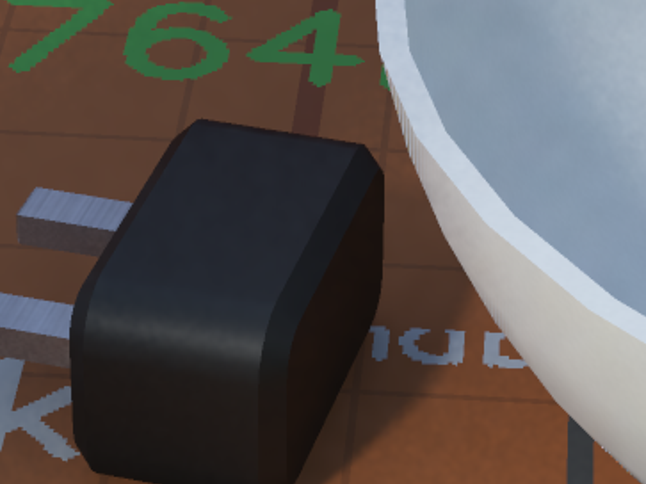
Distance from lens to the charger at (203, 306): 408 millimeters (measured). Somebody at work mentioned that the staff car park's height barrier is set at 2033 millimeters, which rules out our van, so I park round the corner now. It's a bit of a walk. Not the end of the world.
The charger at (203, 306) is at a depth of 408 millimeters.
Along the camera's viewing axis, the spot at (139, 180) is 489 millimeters out.
